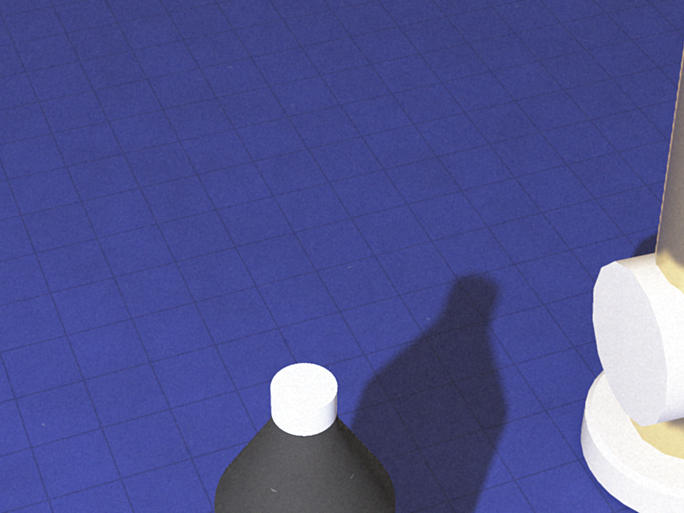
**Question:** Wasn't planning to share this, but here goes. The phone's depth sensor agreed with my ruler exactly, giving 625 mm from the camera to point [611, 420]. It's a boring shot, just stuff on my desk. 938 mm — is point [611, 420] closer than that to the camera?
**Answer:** yes

